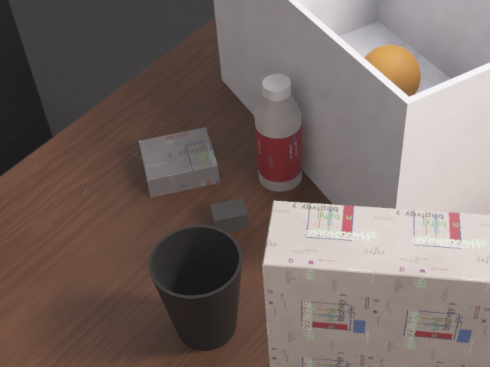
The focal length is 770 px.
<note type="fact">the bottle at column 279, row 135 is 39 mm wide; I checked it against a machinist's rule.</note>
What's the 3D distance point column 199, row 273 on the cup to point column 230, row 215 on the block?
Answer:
77 mm
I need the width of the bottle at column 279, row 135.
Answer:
39 mm
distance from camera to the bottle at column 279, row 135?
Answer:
640 mm
